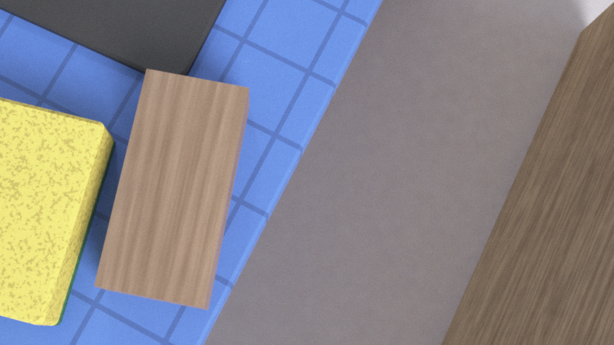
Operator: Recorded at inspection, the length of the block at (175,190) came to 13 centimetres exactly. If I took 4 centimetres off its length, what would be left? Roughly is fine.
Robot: 9 centimetres.
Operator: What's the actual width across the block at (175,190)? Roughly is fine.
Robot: 6 centimetres.
